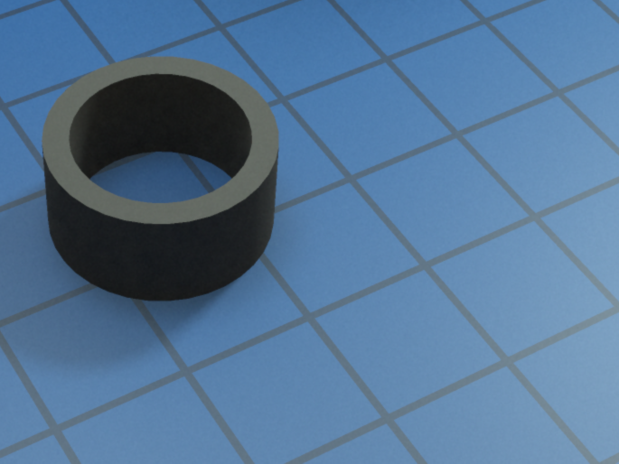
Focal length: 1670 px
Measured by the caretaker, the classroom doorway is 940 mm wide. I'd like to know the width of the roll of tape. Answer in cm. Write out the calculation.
Distance from the camera ≈ 68.5 cm
Opposite edges: (44, 172), (275, 185)
Apparent size = √((275 − 44)² + (185 − 172)²) = 231 px
Actual size = distance from the camera × apparent size ÷ focal length = 68.5 × 231 ÷ 1670 = 9.5 cm
